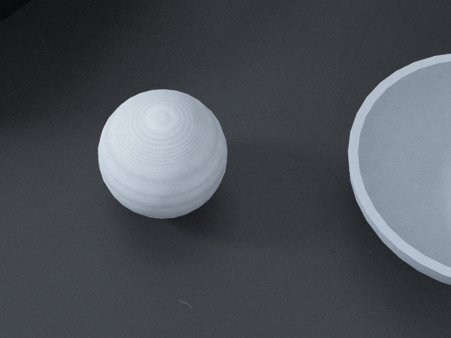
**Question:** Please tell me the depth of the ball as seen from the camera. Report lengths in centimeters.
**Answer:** 30.3 cm

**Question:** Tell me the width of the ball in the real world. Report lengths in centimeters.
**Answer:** 3.9 cm

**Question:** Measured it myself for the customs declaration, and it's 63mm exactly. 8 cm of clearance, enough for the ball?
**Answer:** yep

